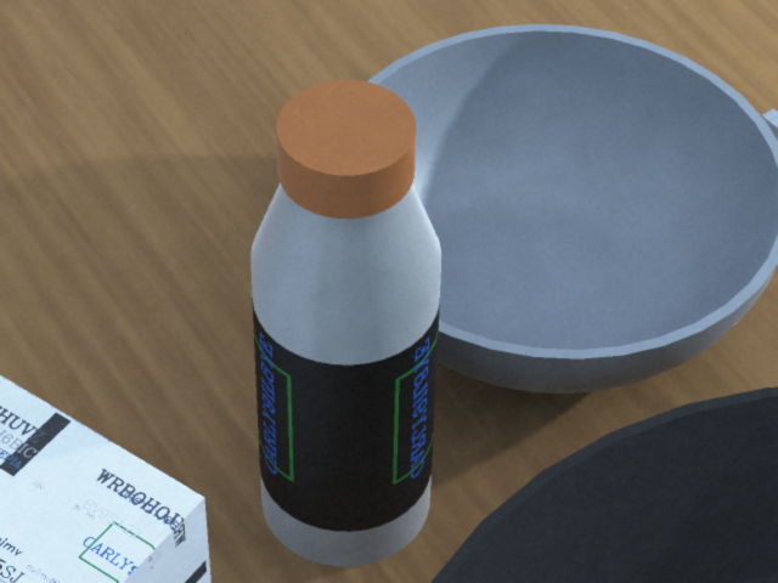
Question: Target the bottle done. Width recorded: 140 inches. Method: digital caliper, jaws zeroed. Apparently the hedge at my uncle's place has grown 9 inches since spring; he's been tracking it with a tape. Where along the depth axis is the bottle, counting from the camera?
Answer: About 19 inches

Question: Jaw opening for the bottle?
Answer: It looks closer to 1.7 inches, so I'd double-check that 140 inches.

